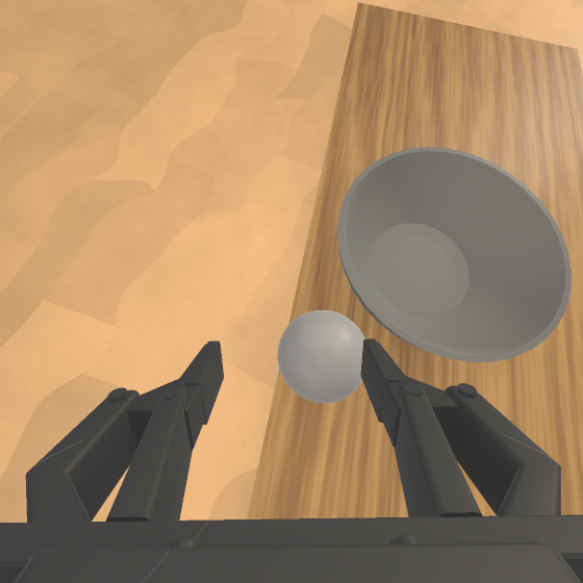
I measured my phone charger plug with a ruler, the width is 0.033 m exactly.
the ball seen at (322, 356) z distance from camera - 0.114 m
